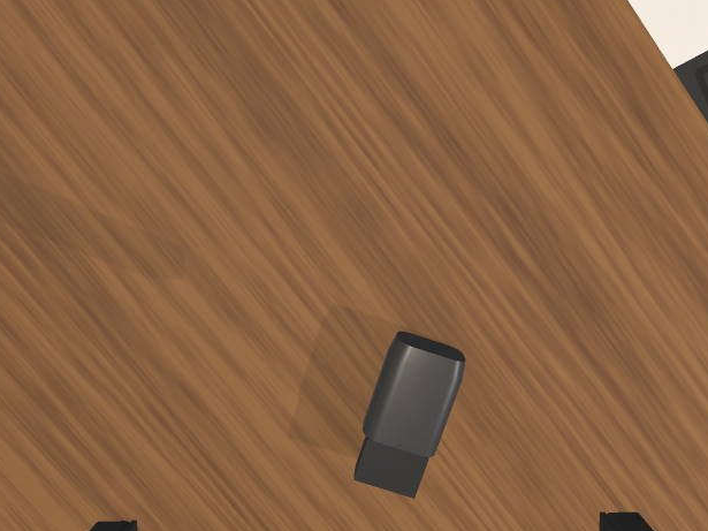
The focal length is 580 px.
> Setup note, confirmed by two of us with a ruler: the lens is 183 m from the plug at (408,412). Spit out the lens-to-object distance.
I think there's been a mix-up: it looks like 183 millimetres, not 183 m.
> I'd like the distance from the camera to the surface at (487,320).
194 millimetres or so.
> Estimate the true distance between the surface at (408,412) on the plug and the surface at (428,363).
It's about 17 millimetres.
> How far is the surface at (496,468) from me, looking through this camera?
About 202 millimetres.
